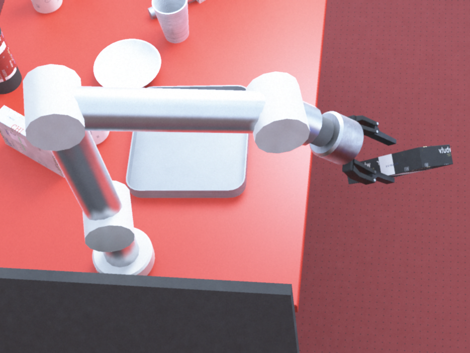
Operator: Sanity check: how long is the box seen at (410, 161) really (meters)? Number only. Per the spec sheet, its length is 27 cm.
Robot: 0.27
